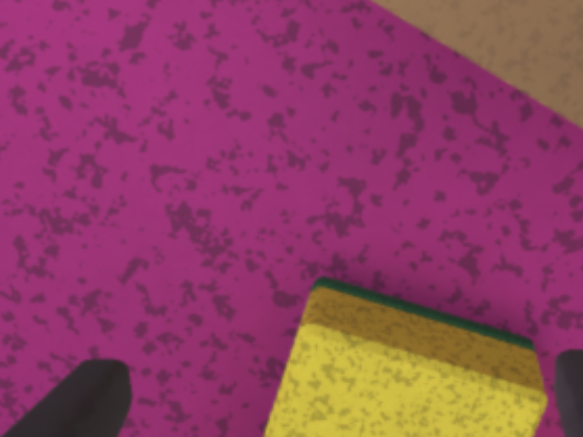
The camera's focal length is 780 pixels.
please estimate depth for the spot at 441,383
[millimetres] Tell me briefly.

About 212 mm.

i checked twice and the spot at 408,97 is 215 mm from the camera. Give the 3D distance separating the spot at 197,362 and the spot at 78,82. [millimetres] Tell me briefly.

I get 93 mm.

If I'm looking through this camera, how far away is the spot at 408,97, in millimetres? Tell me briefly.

215 mm.

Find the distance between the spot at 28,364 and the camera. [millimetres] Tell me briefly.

268 mm from the camera.

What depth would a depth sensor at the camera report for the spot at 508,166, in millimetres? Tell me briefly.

218 mm from the camera.

